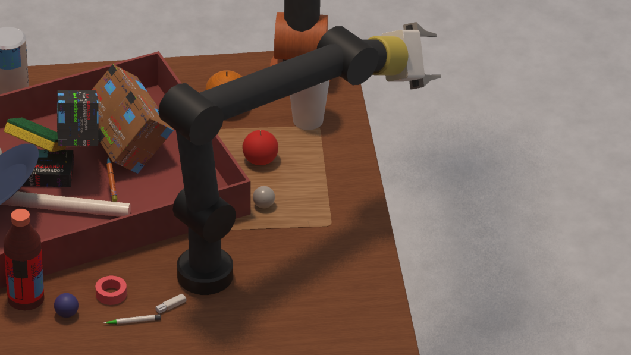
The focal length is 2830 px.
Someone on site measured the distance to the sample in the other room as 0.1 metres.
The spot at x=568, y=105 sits 6.53 metres from the camera.
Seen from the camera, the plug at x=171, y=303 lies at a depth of 4.7 metres.
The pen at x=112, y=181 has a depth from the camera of 4.88 metres.
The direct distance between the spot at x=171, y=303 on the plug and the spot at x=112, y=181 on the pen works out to 0.3 metres.
